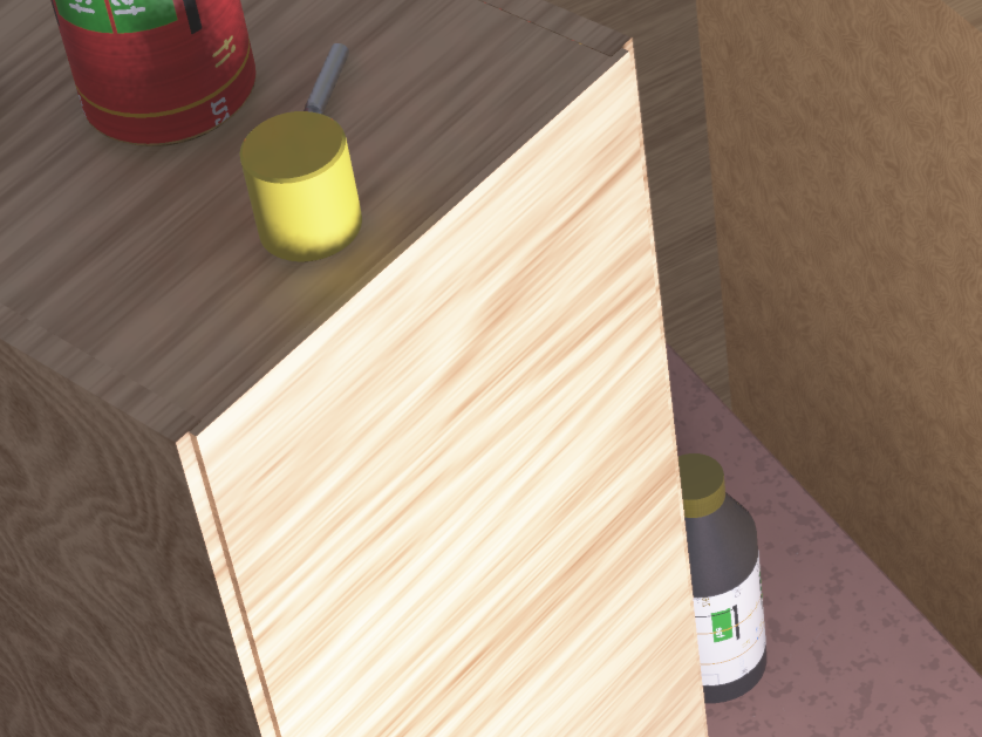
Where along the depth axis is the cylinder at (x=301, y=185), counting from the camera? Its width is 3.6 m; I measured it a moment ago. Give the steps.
3.6 m can't be right, so I'll go by the picture.
Real span ≈ 3.6 cm
Edges: (249, 198), (353, 174)
Span in pixels = √((353 - 249)² + (198 - 174)²) = 107 px
Focal length ≈ 2840 px
Depth = focal length · real span / span in pixels = 2840 · 3.6 / 107 = 95.6 cm
